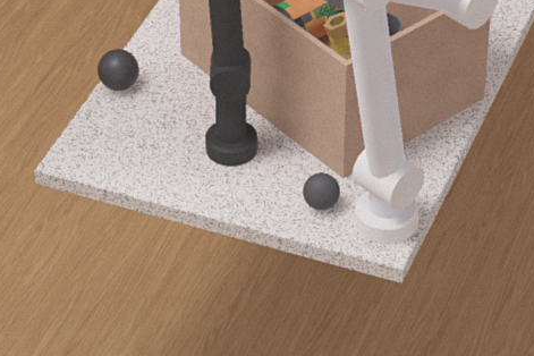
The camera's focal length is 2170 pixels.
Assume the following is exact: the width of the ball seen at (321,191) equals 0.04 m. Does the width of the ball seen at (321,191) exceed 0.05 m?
No.
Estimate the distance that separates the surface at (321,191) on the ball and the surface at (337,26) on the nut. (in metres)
0.2 m.
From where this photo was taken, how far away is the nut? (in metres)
2.46 m.
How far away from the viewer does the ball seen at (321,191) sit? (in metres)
2.39 m.
